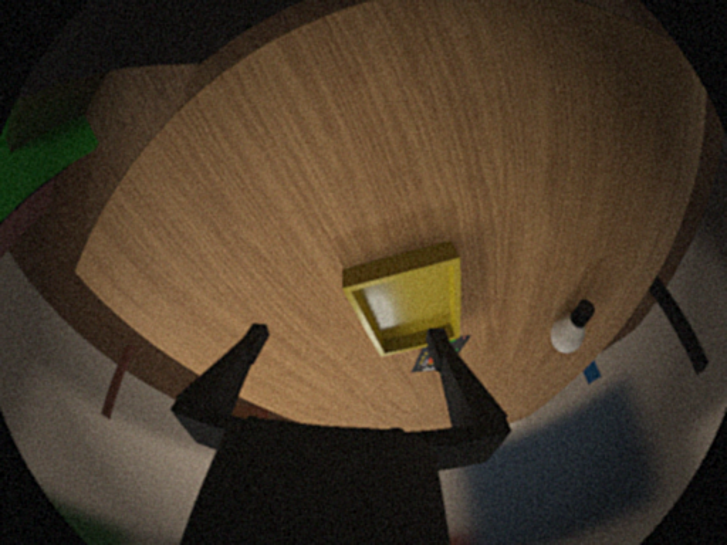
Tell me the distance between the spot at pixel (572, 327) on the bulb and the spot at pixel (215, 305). 38.6 cm
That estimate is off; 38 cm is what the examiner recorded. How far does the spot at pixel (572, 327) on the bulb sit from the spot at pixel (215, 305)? 38 cm
